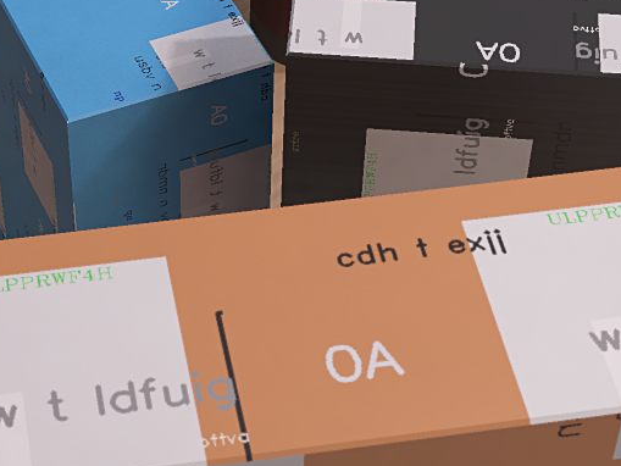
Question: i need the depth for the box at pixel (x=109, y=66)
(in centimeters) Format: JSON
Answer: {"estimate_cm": 57.1}

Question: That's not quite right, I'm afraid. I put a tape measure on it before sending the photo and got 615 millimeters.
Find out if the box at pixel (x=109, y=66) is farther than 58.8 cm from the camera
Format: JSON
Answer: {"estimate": true}

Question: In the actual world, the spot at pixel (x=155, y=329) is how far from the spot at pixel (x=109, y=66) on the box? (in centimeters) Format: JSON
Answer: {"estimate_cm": 26.2}

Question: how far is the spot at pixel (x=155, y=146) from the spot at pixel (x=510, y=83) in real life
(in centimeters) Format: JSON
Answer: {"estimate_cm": 12.7}

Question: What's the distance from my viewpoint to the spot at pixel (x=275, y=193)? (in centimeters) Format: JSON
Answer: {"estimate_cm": 82}

